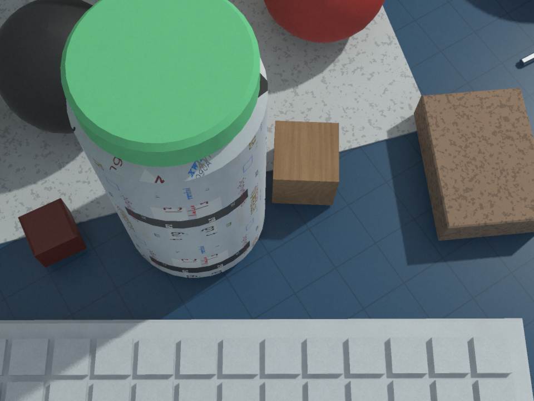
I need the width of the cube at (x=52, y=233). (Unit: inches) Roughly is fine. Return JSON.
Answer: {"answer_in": 1}
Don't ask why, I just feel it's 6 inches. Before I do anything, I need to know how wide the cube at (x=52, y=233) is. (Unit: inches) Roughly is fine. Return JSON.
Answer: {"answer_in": 1}
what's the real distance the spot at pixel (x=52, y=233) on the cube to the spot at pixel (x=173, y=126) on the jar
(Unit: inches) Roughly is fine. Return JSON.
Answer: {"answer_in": 6}
